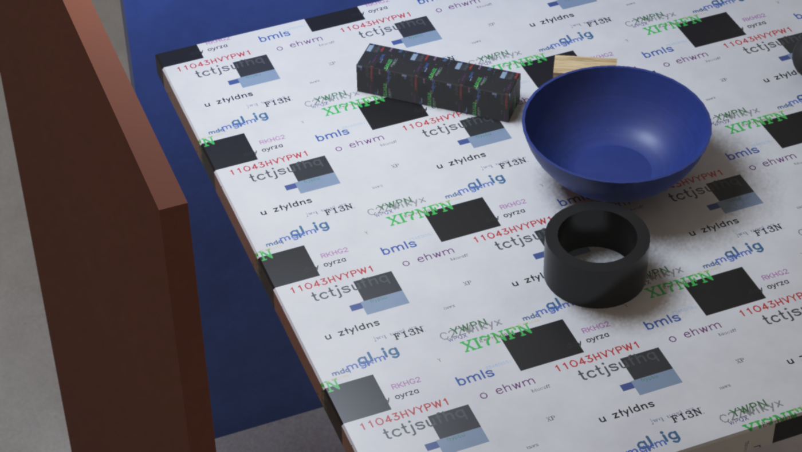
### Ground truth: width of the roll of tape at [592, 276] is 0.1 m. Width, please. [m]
That's given as 0.1 m.

